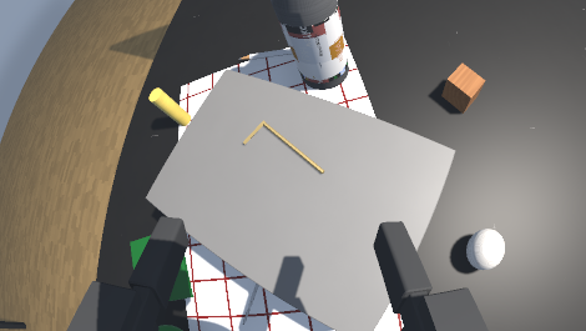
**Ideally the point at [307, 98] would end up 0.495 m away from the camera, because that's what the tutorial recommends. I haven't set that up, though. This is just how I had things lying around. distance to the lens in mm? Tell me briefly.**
Along the camera's viewing axis, the point at [307, 98] is 252mm out.

